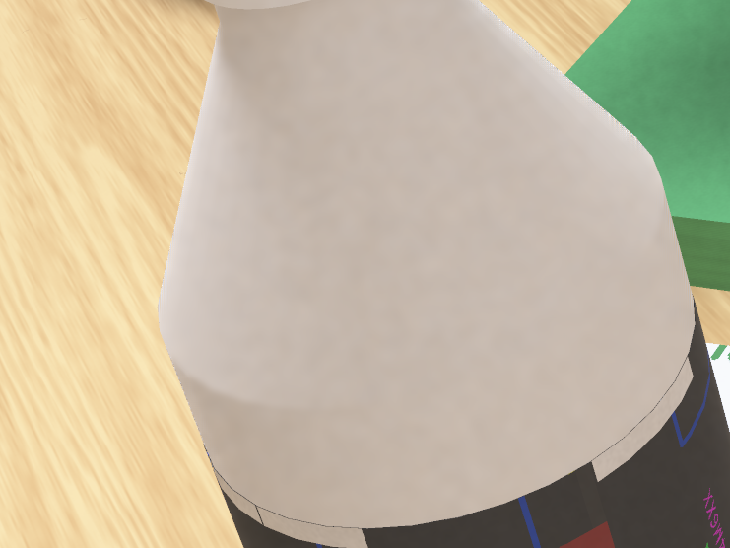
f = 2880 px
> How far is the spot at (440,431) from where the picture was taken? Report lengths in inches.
roughly 13.5 inches
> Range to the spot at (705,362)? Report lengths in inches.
roughly 14.6 inches
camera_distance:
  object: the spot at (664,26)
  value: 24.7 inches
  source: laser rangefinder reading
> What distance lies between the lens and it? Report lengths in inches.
24.7 inches
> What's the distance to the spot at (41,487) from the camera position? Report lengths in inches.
roughly 22.9 inches
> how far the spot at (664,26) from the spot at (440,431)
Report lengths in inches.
roughly 11.8 inches
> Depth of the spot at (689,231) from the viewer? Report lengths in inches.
roughly 22.3 inches
